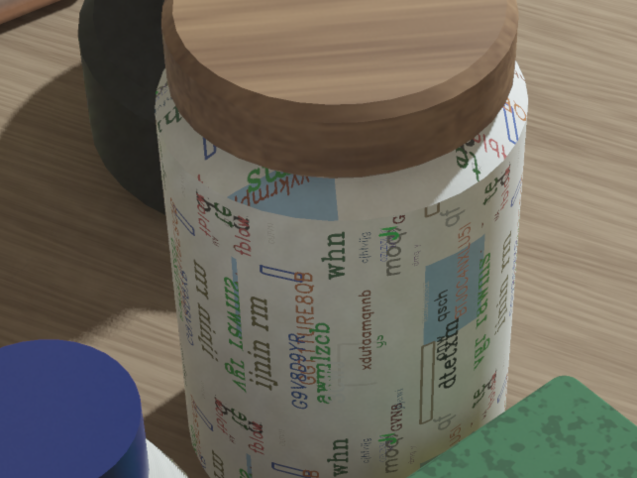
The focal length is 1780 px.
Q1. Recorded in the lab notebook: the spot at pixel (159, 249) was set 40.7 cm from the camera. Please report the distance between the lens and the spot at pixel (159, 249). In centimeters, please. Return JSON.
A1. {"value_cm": 40.7}

